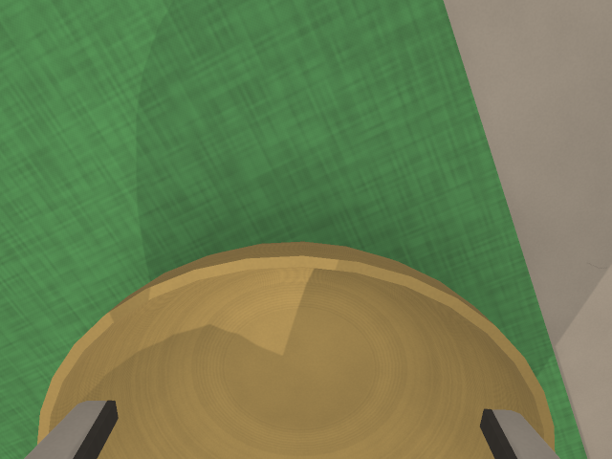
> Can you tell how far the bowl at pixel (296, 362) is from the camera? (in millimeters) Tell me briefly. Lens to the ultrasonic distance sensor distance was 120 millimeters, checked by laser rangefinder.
The bowl at pixel (296, 362) is at a depth of 183 millimeters.
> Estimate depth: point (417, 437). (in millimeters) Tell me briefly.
The distance from the camera to point (417, 437) is 183 millimeters.
